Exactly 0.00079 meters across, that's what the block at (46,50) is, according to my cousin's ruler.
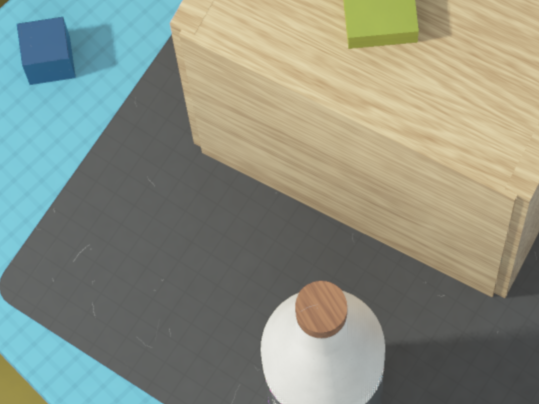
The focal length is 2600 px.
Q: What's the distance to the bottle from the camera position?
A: 1.54 meters.
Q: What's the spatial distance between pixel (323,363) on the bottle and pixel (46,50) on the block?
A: 0.37 meters.
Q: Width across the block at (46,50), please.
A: That 0.00079 meters doesn't fit this picture. I'd estimate 0.04 meters.
